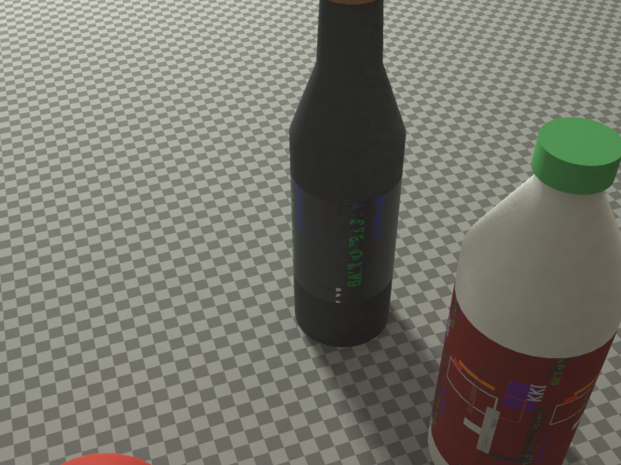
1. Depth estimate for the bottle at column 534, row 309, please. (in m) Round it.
Around 0.29 metres.
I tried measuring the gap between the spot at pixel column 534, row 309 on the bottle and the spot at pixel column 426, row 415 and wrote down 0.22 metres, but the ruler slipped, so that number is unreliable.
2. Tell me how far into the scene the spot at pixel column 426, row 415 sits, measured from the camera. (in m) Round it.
The spot at pixel column 426, row 415 sits about 0.42 metres away.
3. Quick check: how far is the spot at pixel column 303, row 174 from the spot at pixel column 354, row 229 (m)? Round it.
0.04 metres or so.
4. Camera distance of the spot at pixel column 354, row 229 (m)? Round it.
I'd say 0.39 metres.
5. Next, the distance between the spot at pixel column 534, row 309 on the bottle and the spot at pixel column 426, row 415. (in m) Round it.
That's roughly 0.15 metres.
